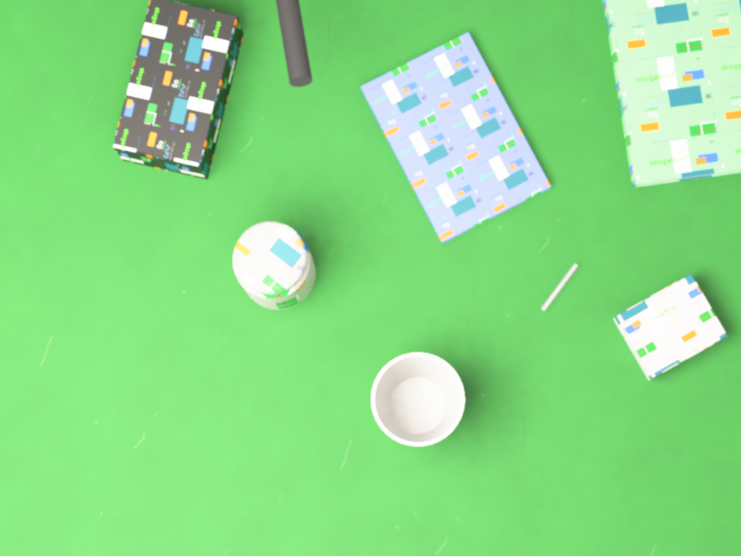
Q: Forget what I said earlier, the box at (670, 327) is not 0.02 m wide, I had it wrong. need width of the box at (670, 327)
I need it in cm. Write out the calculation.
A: Distance ~ 176.6 cm
Edges: (631, 348), (708, 305)
Span in pixels = sqrt((708 - 631)**2 + (348 - 305)**2) = 88 px
Focal length ~ 1790 px
True span = distance * span in pixels / focal length = 176.6 * 88 / 1790 = 8.7 cm
